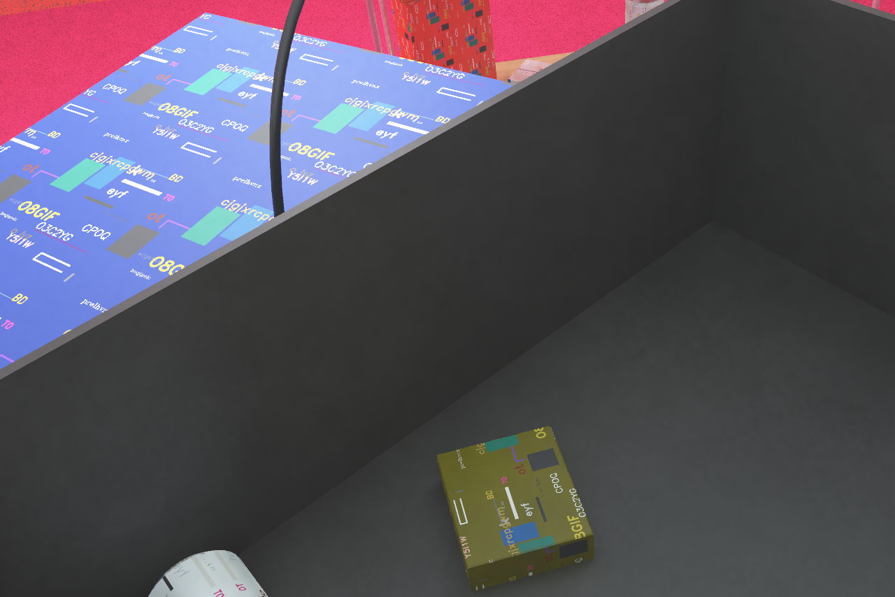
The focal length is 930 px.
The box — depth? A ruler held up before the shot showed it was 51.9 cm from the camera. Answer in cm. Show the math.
Depth ≈ 51.9 cm (as stated)
So the depth is 51.9 cm.
